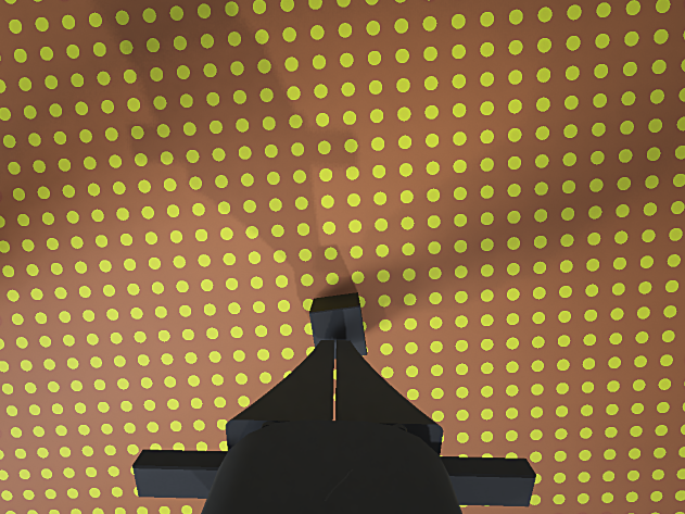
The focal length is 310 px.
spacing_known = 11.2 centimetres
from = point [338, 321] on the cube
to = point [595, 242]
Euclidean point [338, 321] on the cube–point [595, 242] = 11.2 centimetres
